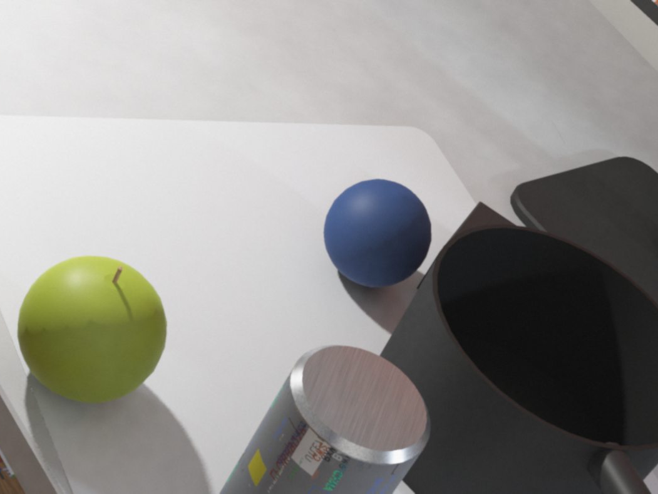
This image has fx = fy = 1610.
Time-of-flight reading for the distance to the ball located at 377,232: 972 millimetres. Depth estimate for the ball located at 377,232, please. 972 millimetres.
